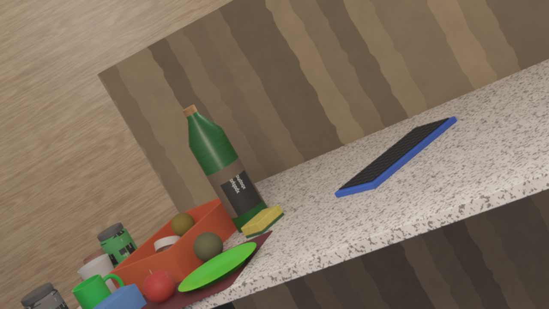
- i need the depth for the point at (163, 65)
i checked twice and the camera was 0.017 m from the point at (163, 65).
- It looks closer to 3.18 m, so I'd double-check that 0.017 m.
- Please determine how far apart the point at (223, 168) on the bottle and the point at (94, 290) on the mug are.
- 0.4 m
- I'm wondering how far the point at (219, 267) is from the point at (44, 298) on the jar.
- 0.38 m
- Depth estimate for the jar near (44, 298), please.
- 2.51 m
